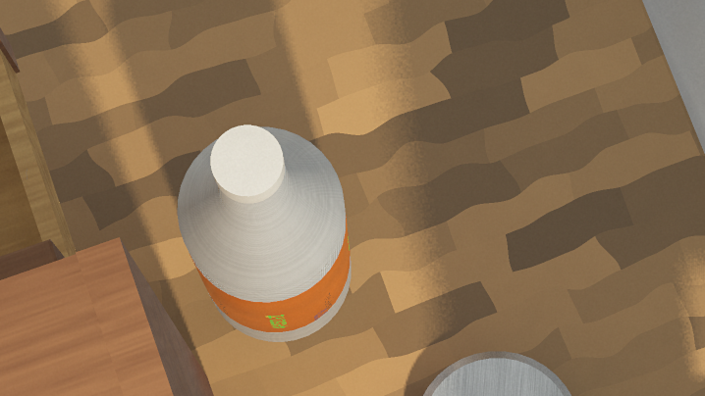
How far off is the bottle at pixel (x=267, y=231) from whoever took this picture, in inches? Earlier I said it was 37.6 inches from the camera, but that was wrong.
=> 46.1 inches
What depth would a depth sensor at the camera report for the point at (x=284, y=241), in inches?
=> 46.6 inches
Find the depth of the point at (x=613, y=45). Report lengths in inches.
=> 55.9 inches
